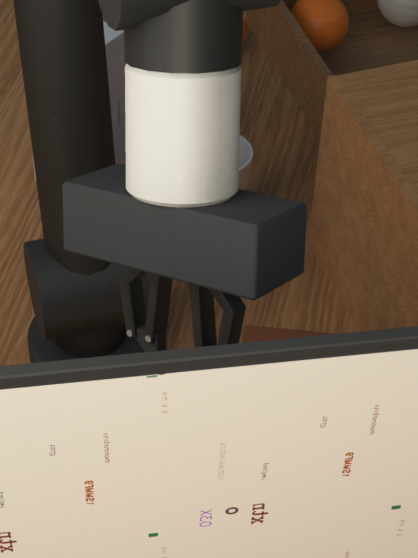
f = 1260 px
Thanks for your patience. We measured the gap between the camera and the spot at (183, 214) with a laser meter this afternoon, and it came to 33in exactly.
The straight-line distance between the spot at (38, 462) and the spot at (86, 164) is 19in.
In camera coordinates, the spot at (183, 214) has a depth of 33in.
